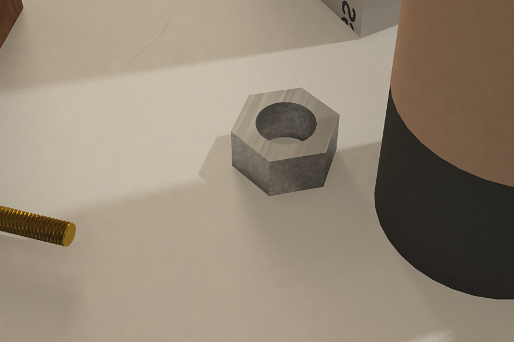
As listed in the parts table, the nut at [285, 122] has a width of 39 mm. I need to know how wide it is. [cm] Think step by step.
Actual size ≈ 3.9 cm (given)
No estimate is needed, so the answer is 3.9 cm.
